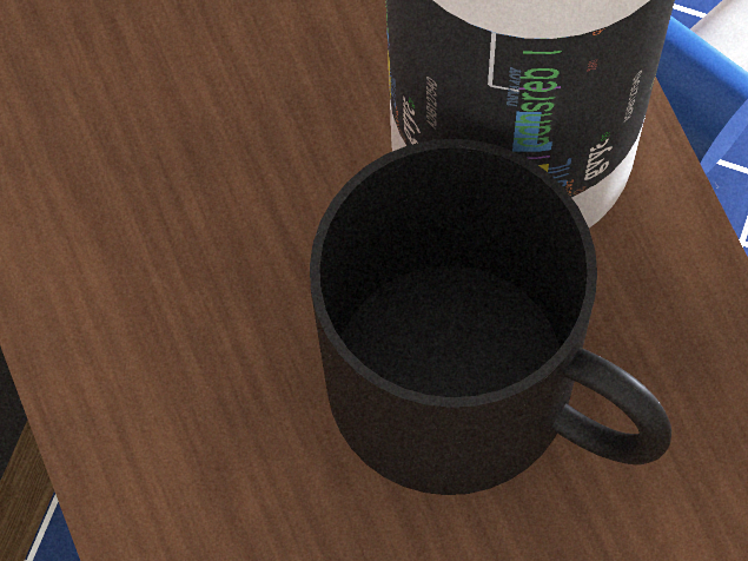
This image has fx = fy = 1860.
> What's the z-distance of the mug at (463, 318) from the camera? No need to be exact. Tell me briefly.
Maybe 65cm.
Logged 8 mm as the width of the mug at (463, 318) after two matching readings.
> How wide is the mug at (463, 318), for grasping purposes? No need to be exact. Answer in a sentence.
Roughly 8cm. The 8 mm figure must have the wrong number or unit.
